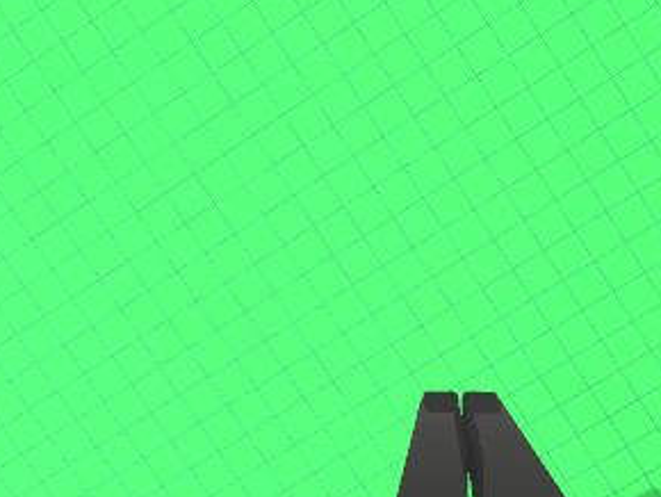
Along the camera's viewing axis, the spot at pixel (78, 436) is 25.8 cm out.
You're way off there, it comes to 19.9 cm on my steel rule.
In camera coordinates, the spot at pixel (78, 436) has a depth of 19.9 cm.
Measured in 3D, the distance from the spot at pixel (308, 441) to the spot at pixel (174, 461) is 3.9 cm.
